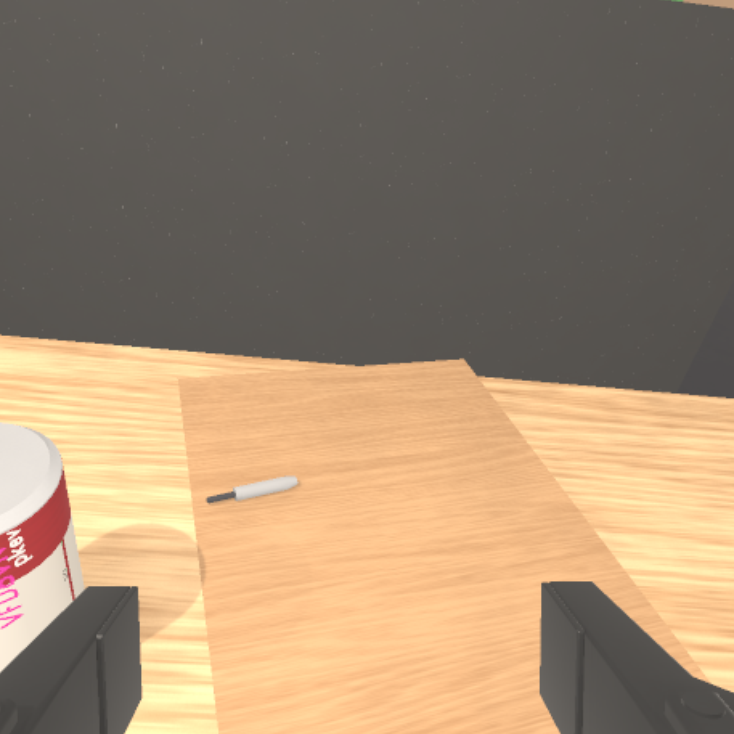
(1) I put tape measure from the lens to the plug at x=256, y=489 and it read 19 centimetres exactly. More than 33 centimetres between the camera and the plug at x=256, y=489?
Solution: No
